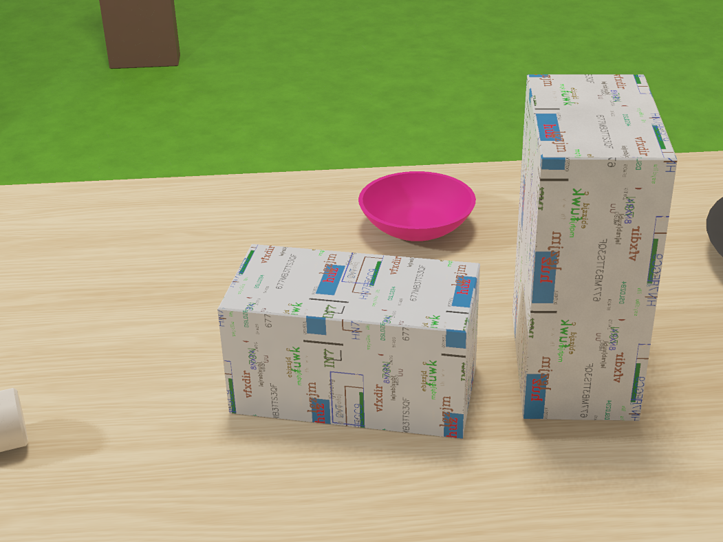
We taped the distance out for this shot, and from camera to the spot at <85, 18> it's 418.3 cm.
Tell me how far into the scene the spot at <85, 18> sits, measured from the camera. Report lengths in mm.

4183

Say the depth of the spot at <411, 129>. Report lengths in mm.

3343

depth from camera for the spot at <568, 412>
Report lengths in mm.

719

